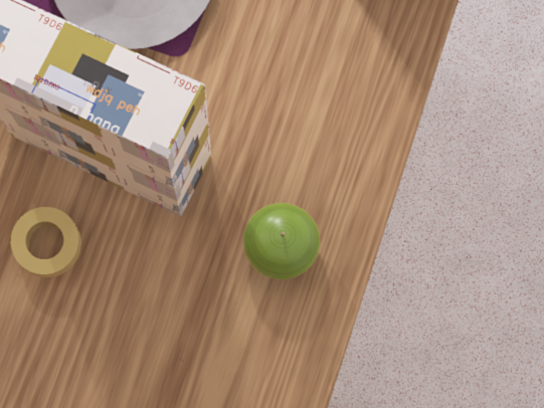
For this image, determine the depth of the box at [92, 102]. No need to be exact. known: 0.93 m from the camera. From what you told me, 0.93 m.
